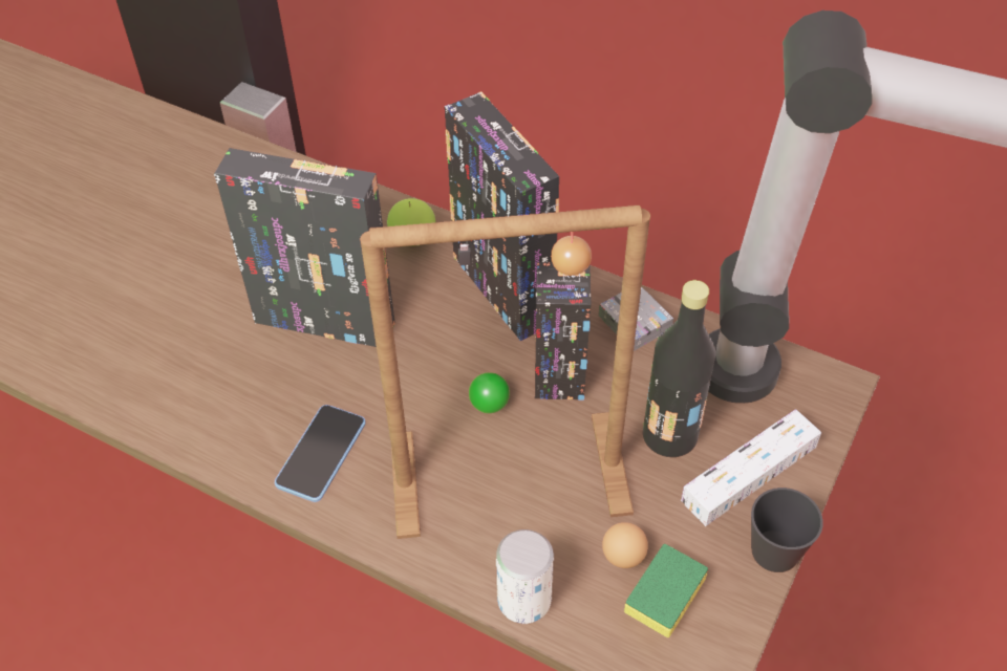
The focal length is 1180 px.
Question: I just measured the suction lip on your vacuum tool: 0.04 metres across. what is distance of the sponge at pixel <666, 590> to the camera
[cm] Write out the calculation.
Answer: Actual span ≈ 6.5 cm
Endpoints: (643, 575), (689, 604)
Span in pixels = √((689 - 643)² + (604 - 575)²) = 54 px
Depth = focal length × actual span / span in pixels = 1180 × 6.5 / 54 = 142.0 cm
